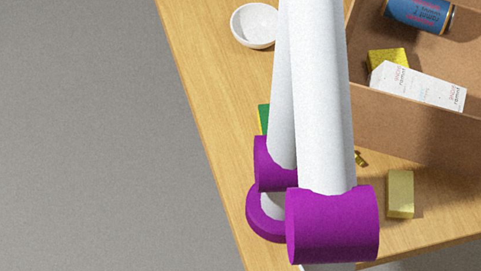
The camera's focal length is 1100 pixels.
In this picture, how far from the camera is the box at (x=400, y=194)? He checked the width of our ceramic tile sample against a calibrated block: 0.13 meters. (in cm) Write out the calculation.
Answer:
True span ≈ 4.7 cm
Endpoints: (386, 194), (413, 194)
Span in the image = 413 - 386 = 27 px
Distance = focal length · true span / span in the image = 1100 · 4.7 / 27 = 191.5 cm
